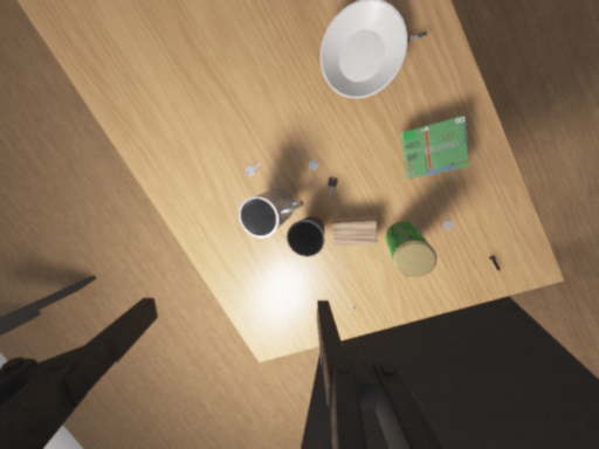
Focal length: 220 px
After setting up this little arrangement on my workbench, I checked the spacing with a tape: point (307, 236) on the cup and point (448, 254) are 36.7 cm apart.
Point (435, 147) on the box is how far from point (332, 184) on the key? 23.7 cm
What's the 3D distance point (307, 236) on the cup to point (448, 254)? 36.7 cm
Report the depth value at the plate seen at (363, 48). 48 cm
